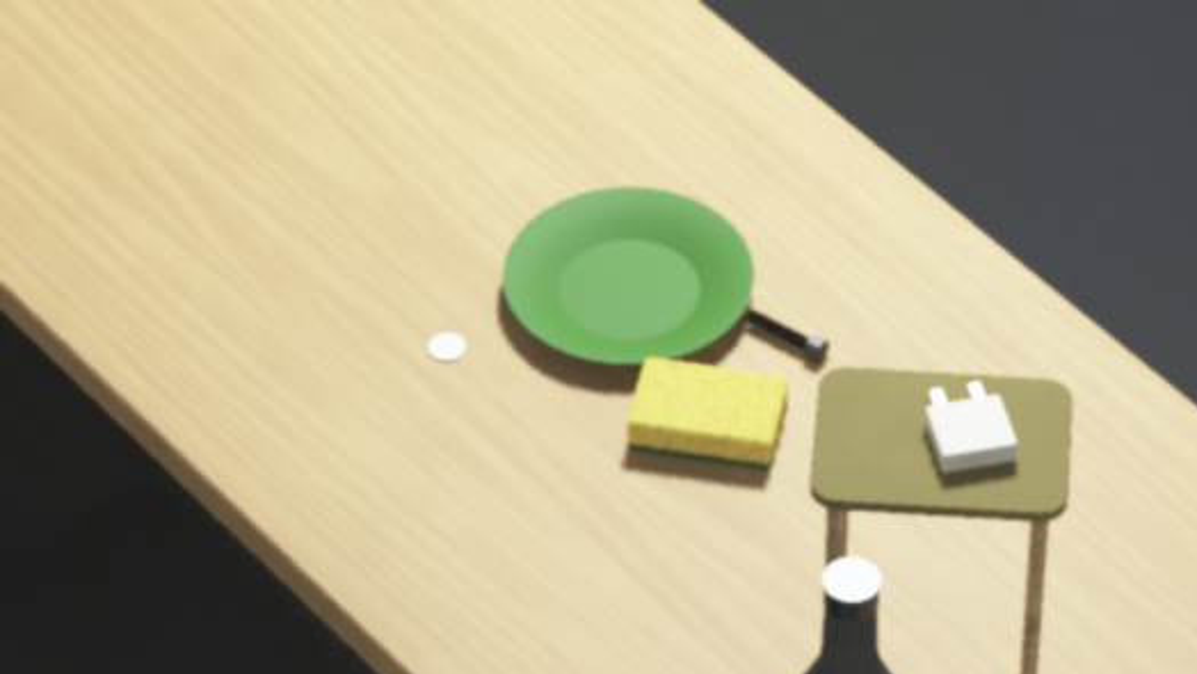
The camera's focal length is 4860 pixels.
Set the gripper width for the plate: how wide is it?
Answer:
0.16 m or so.
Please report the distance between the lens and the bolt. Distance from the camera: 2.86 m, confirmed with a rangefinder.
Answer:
The camera is 2.86 m from the bolt.
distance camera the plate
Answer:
2.9 m.
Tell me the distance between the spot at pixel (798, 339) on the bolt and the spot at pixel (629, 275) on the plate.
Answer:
0.12 m
